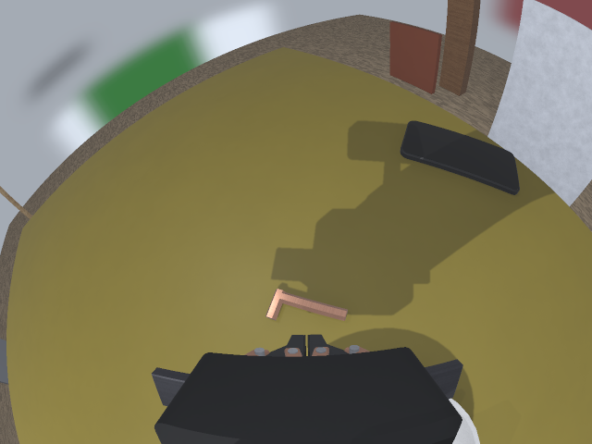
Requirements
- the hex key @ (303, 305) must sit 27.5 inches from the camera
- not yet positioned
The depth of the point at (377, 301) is 6.9 inches.
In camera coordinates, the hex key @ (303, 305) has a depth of 6.9 inches.
